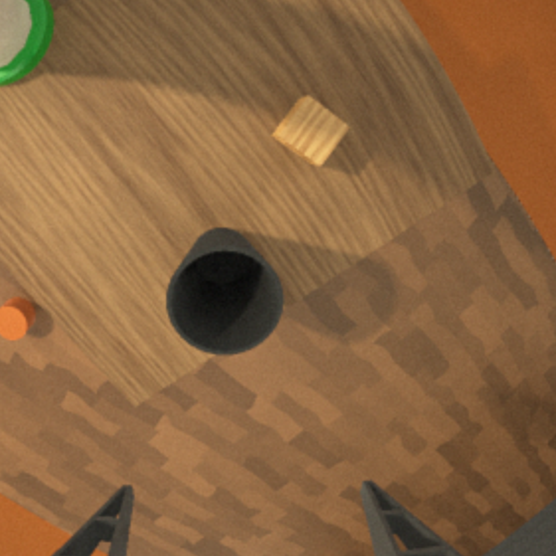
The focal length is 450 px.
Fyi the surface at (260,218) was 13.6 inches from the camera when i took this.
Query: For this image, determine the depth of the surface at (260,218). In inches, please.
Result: 13.6 inches.
